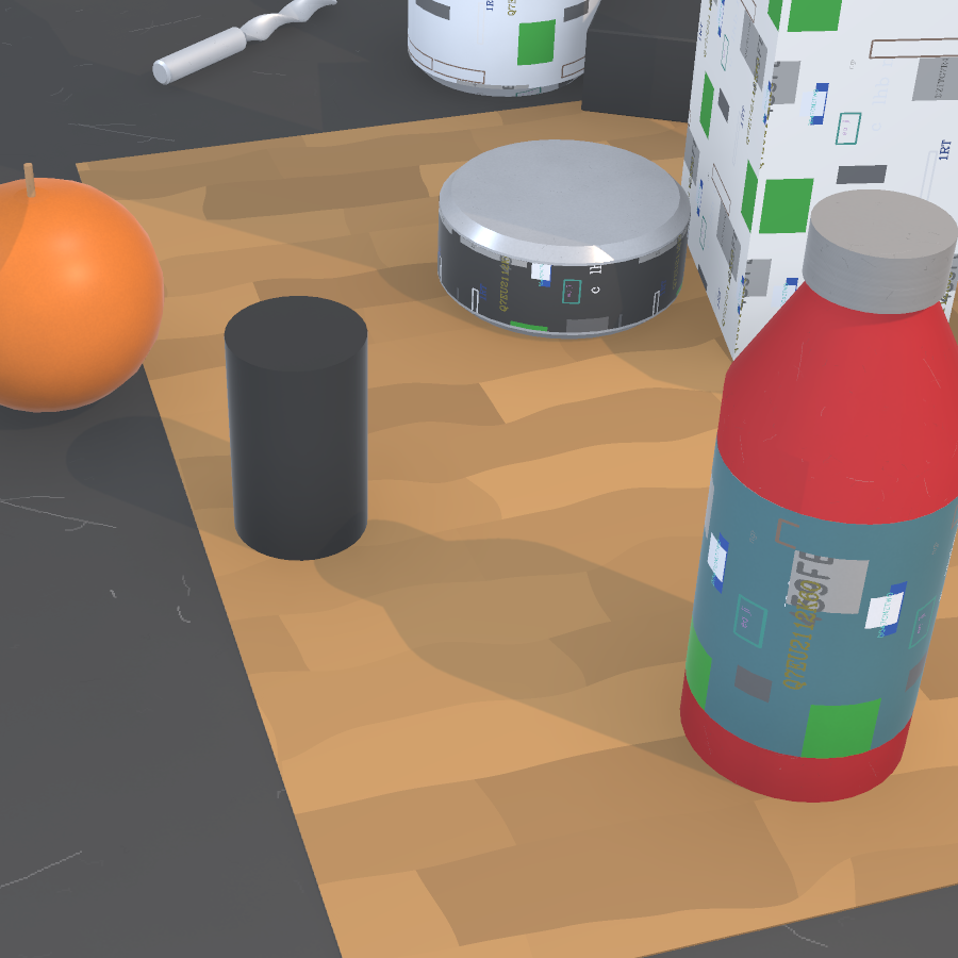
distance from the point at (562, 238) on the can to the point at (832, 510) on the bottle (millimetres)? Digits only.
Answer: 223
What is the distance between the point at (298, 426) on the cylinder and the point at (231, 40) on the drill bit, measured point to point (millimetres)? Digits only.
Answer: 349
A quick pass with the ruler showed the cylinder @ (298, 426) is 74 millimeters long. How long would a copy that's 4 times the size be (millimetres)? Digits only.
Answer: 296
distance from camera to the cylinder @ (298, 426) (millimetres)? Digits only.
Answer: 497
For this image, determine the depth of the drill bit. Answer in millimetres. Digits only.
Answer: 799
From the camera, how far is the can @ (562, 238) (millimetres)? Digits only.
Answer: 602
